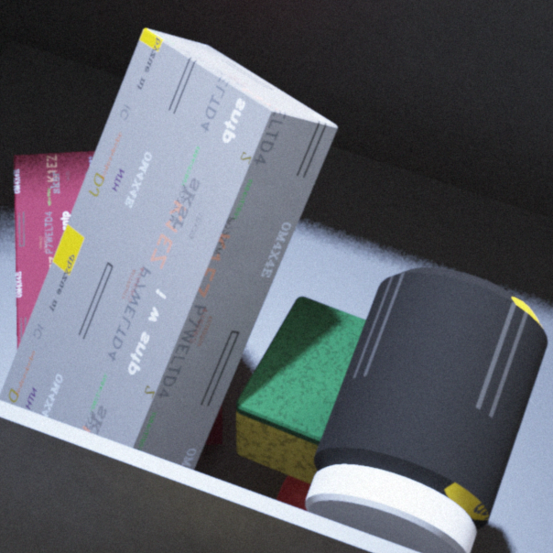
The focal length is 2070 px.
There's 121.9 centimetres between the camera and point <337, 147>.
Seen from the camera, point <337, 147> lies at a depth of 121.9 centimetres.
